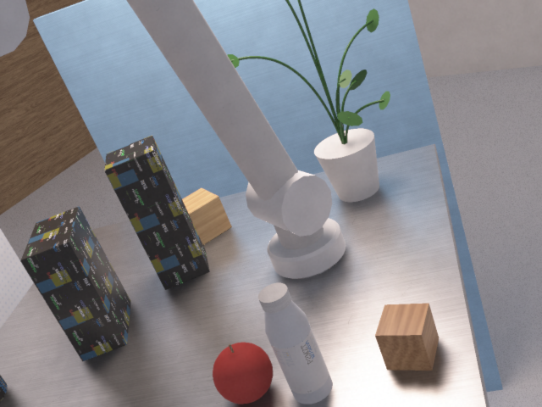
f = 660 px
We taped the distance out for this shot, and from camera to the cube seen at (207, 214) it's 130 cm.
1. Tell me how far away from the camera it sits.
No need to estimate: it's 130 cm.
